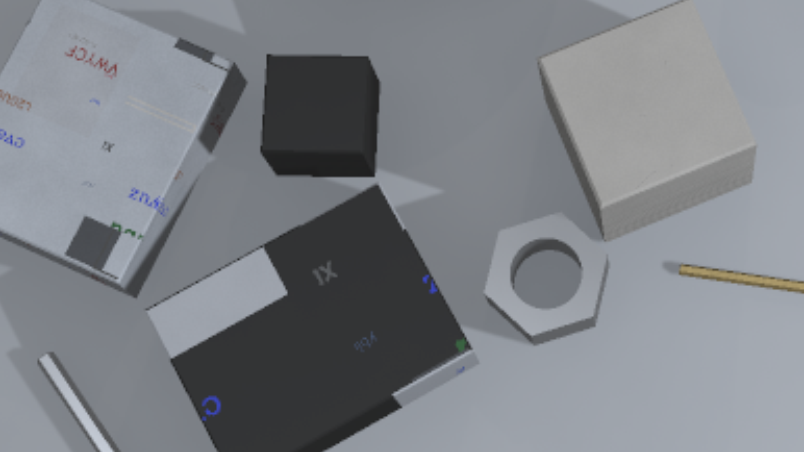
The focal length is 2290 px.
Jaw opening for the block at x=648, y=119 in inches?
2.3 inches
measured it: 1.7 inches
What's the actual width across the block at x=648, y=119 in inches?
1.7 inches
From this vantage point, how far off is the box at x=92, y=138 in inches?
22.8 inches
